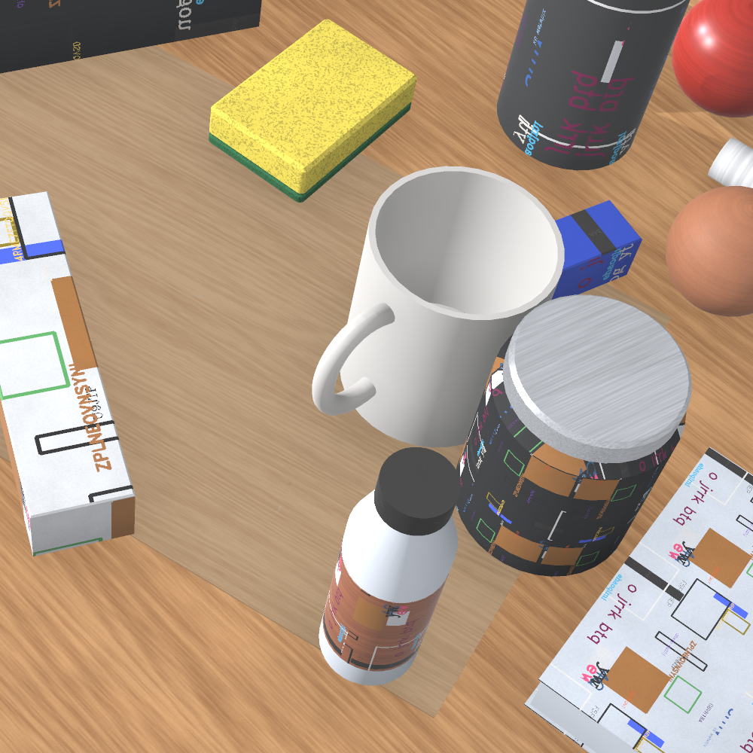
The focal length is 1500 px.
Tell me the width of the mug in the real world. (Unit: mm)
75 millimetres

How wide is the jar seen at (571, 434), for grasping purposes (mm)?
81 millimetres

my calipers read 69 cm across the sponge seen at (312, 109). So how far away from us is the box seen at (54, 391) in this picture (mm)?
658 millimetres

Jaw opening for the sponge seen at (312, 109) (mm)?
I think there's been a mix-up: it looks like 69 millimetres, not 69 cm.

